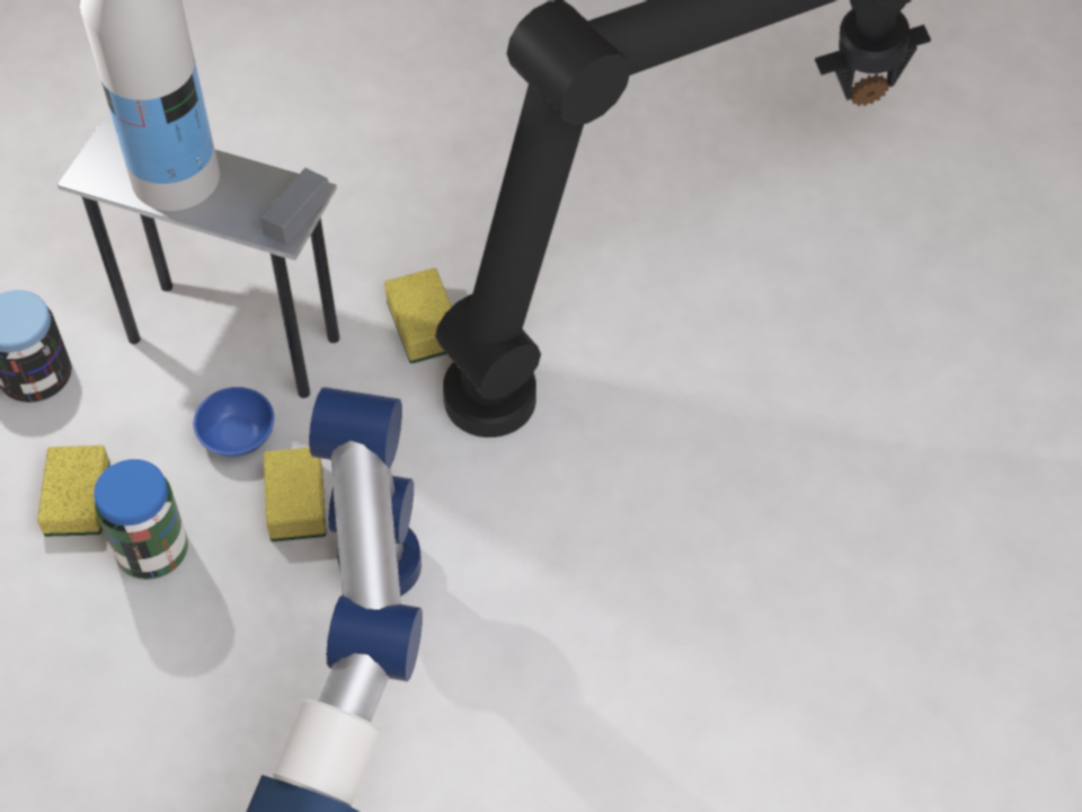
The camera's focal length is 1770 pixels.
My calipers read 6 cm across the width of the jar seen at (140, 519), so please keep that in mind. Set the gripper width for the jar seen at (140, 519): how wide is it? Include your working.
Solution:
True span = 6.0 cm (given)
There's nothing to calculate: the width is 6.0 cm.
